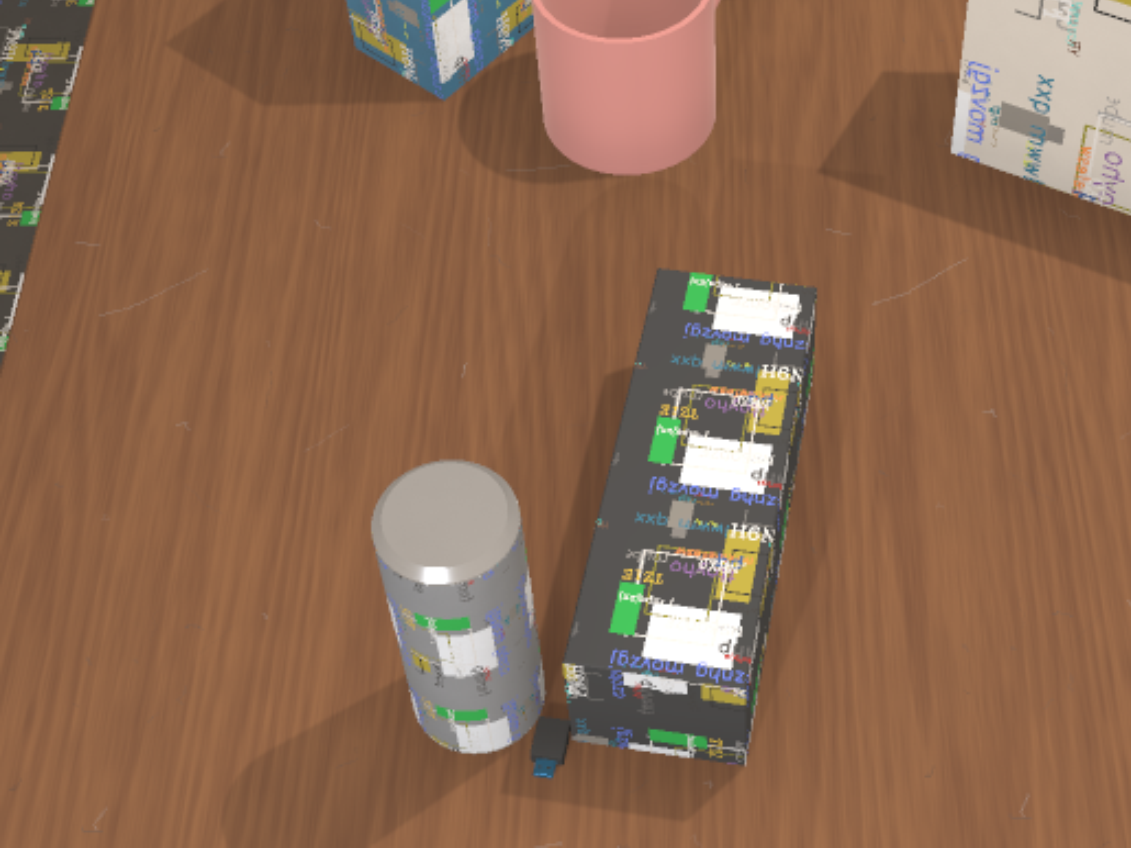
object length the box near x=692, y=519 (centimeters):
21
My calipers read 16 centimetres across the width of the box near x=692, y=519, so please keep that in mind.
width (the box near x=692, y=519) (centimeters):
16
